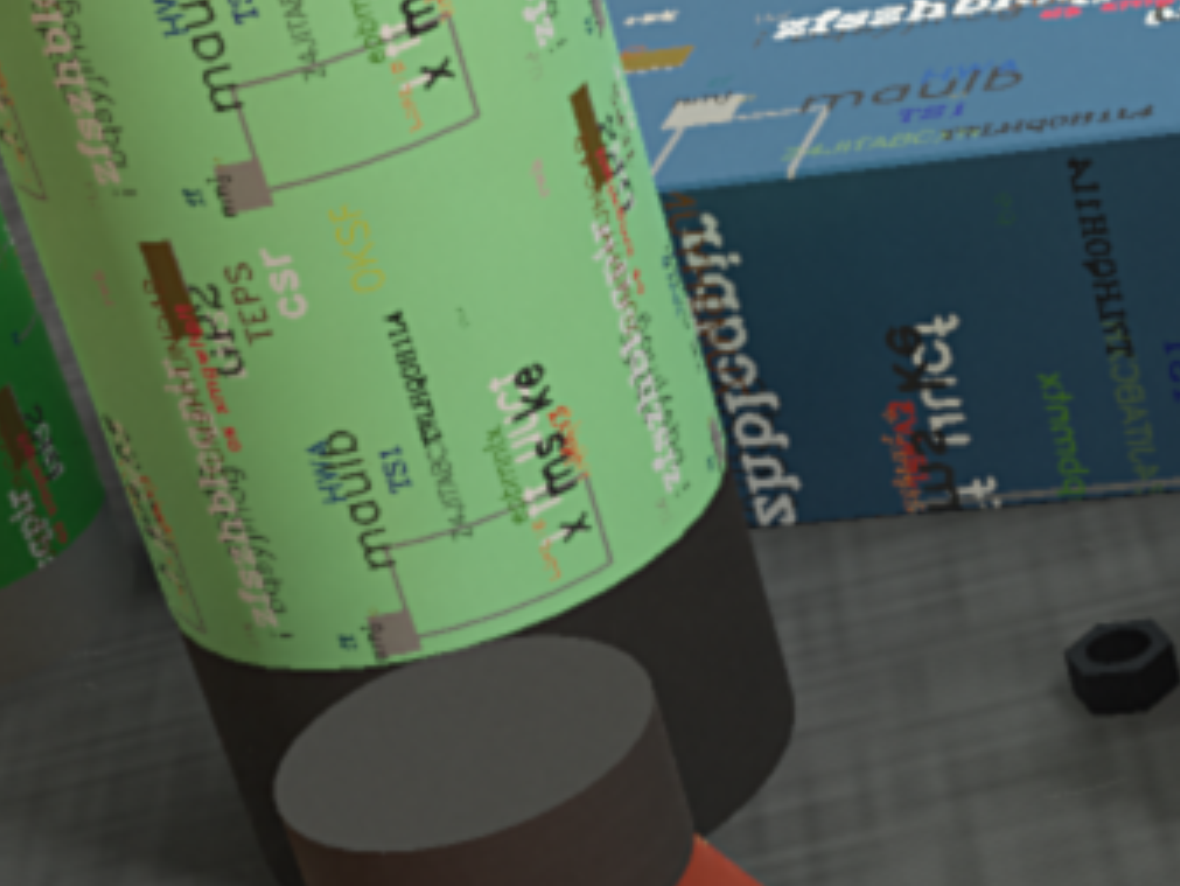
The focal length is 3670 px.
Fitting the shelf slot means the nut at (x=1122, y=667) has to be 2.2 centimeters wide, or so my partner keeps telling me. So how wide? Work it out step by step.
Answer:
Distance from the camera ≈ 48.1 cm
Endpoints: (1067, 676), (1175, 660)
Size in pixels = √((1175 − 1067)² + (676 − 660)²) = 109 px
Real size = distance from the camera × size in pixels ÷ focal length = 48.1 × 109 ÷ 3670 = 1.4 cm
